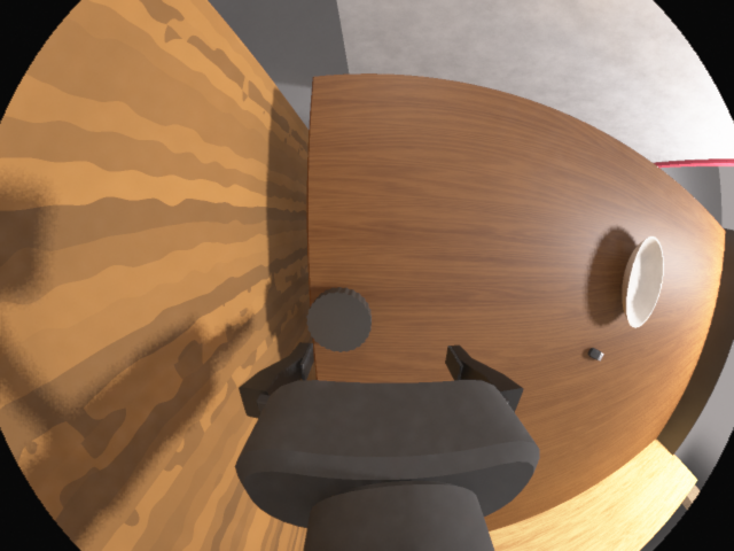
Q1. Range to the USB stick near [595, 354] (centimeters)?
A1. 24

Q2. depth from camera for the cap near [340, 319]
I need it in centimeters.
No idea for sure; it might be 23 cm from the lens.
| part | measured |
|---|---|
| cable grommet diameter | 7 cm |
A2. 22

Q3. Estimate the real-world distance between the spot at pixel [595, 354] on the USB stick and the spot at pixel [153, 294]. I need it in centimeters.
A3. 47

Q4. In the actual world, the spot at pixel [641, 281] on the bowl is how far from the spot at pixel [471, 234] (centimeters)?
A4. 34

